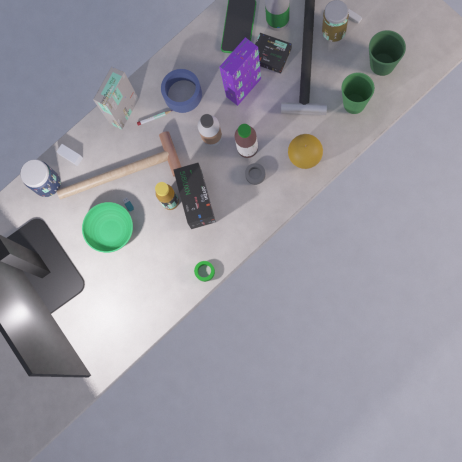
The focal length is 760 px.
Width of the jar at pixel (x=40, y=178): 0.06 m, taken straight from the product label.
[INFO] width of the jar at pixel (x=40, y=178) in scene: 0.06 m
